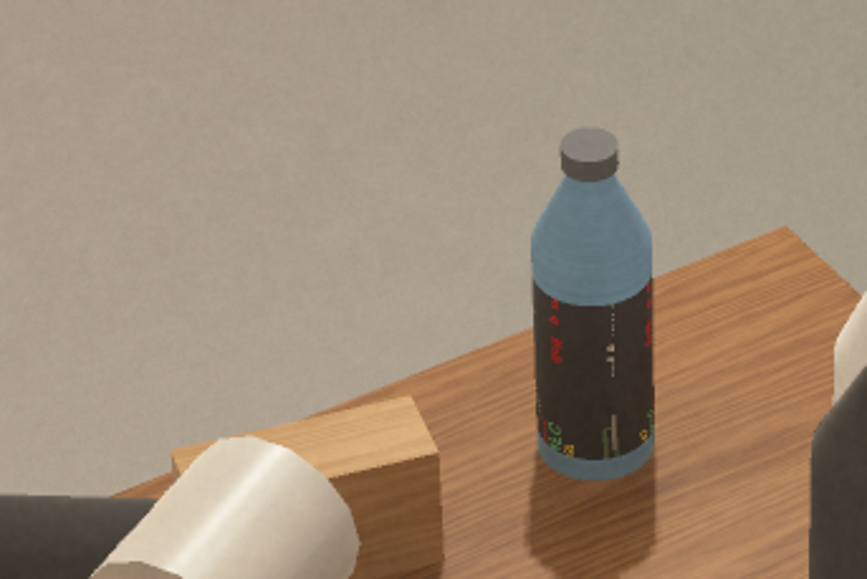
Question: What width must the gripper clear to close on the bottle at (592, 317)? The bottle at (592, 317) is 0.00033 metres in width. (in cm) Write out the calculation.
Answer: 0.00033 metres can't be right, so I'll go by the picture.
Depth ≈ 245.1 cm
Edge pixels: (535, 304), (651, 302)
Size in pixels = √((651 − 535)² + (304 − 302)²) = 116 px
Focal length ≈ 4650 px
True size = depth × size in pixels / focal length = 245.1 × 116 / 4650 = 6.1 cm
